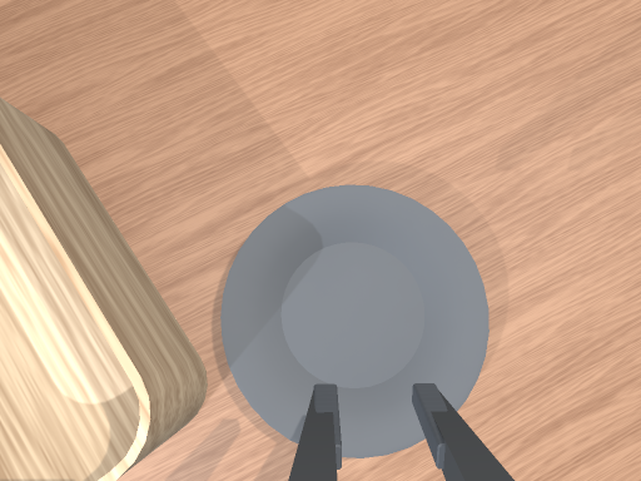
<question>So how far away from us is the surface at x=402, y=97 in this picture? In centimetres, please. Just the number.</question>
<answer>29.4</answer>
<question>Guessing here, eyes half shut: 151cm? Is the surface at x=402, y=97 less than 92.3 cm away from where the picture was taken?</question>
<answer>Yes</answer>
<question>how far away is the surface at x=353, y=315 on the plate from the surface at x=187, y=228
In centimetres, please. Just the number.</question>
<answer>13.1</answer>
